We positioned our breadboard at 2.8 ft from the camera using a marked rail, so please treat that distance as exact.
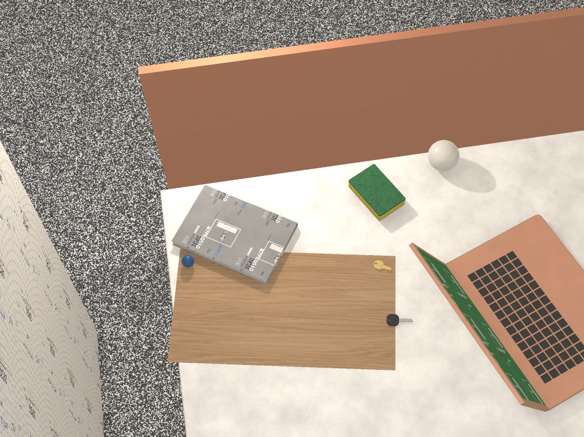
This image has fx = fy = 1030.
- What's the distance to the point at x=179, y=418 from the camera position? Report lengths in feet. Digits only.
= 8.8
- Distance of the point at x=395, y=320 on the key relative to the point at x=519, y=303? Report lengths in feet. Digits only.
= 0.8
